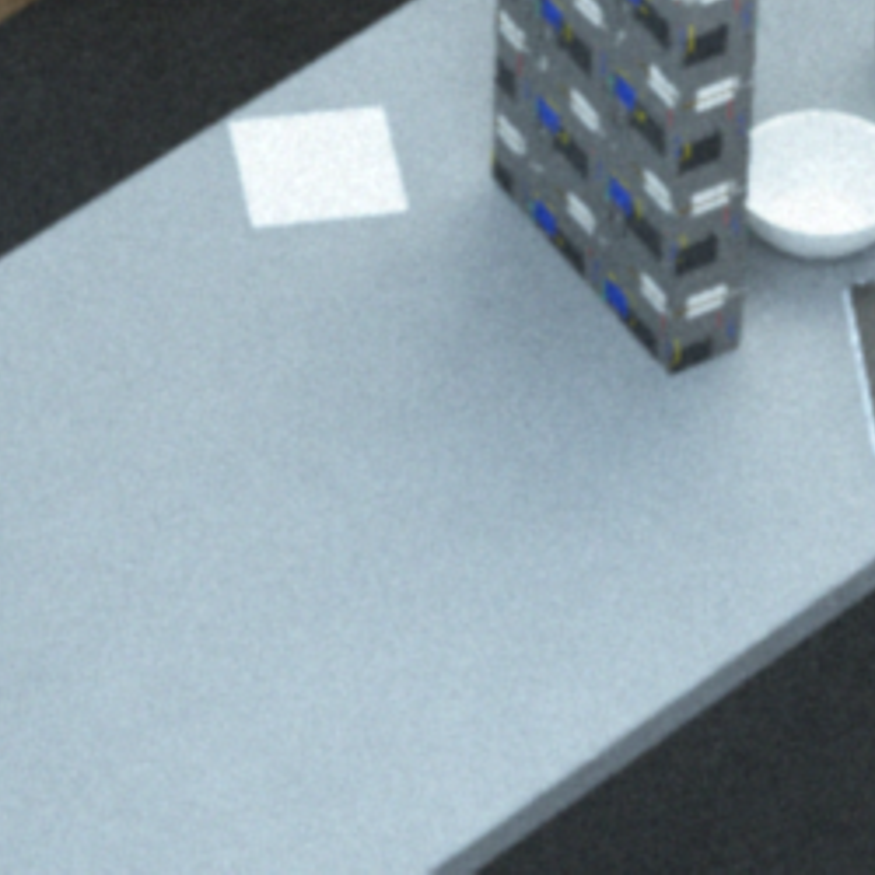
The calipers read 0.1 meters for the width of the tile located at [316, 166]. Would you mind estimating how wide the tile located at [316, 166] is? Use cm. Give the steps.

Physical span ≈ 10.0 cm (as stated)
So the width is 10.0 cm.
